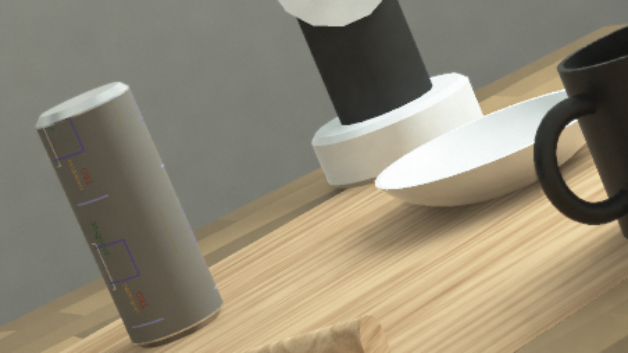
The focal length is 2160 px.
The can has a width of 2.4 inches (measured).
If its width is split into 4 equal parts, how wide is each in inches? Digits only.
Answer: 0.6
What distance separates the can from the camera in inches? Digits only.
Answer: 51.3
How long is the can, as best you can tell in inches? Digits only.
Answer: 6.3
